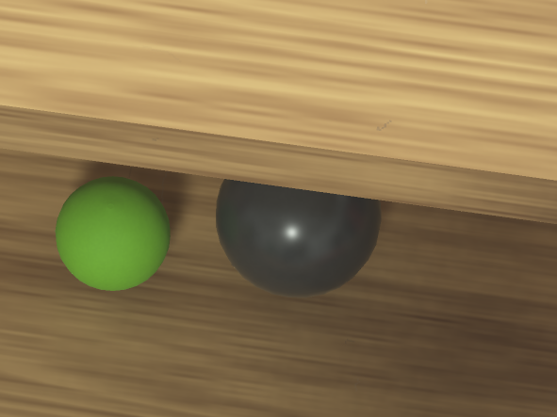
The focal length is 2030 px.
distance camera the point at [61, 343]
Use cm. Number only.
49.1
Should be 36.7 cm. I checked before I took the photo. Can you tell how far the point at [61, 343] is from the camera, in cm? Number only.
36.7
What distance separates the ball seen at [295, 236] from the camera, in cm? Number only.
35
